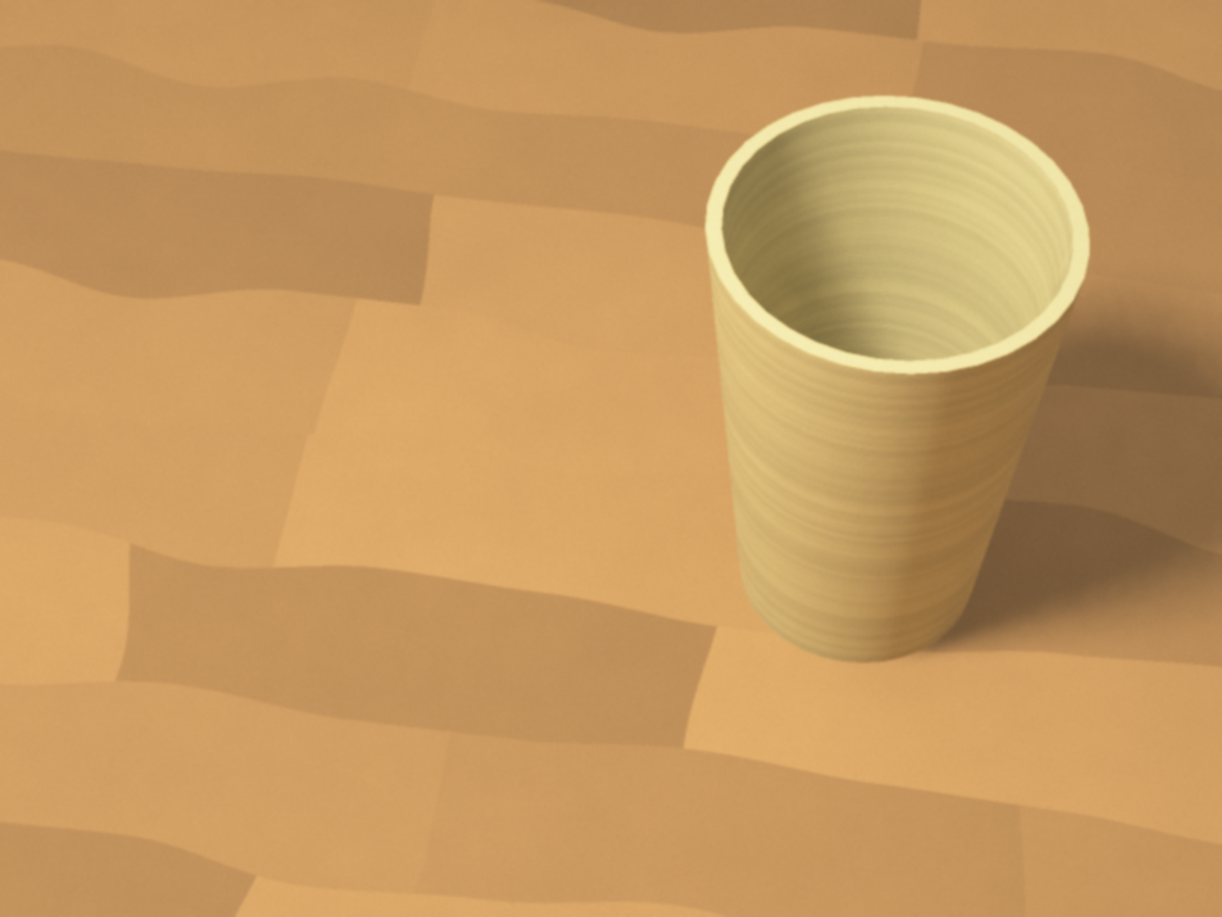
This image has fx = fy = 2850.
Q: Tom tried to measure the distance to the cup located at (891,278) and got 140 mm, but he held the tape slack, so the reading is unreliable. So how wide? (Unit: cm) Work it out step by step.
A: Depth ≈ 55.8 cm
Edges: (715, 319), (1028, 431)
Apparent size = sqrt((1028 - 715)^2 + (431 - 319)^2) = 332 px
Real size = depth * apparent size / focal length = 55.8 * 332 / 2850 = 6.5 cm
